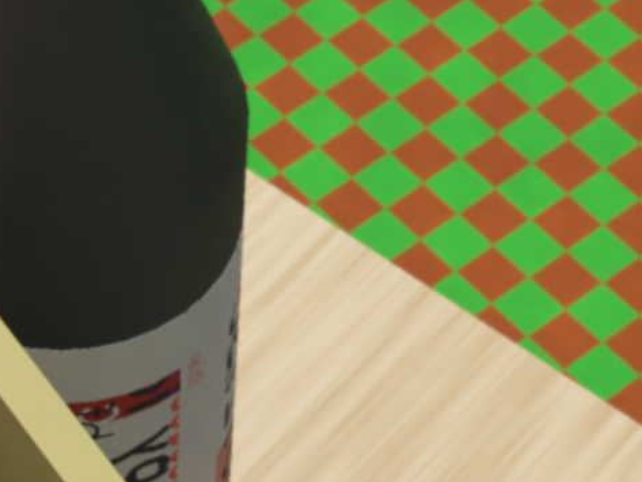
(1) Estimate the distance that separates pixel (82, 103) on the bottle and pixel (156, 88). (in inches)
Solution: 0.5 in
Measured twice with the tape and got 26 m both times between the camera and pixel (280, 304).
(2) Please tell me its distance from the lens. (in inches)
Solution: It looks closer to 26.2 in, so I'd double-check that 26 m.
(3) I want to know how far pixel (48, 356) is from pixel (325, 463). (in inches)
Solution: 5.4 in
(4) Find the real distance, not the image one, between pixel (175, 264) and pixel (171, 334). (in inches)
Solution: 0.7 in
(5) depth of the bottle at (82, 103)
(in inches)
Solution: 19 in
